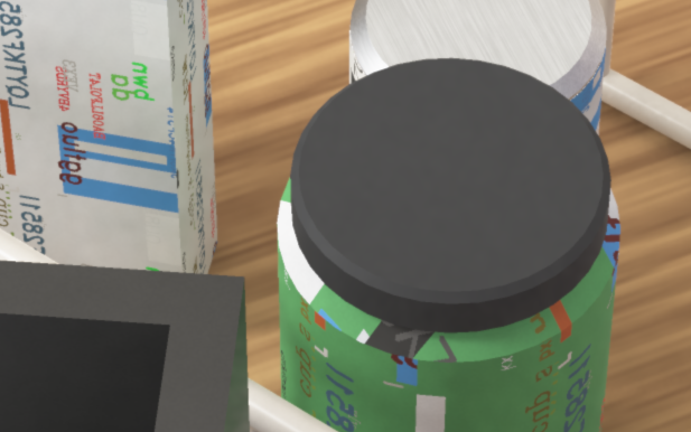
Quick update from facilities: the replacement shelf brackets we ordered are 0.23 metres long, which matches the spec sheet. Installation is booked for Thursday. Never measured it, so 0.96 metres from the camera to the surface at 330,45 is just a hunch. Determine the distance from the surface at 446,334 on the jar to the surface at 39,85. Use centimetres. Close to 15.5 centimetres.
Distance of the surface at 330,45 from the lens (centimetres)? Roughly 108.9 centimetres from the viewpoint.
